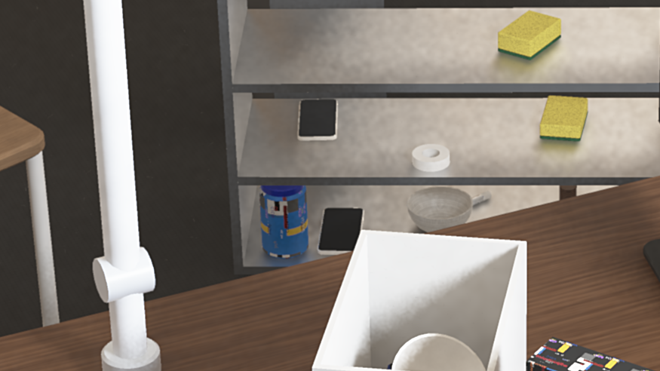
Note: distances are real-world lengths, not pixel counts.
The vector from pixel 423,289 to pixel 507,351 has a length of 0.21 m.
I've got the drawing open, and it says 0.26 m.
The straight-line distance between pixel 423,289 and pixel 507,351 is 0.26 m.
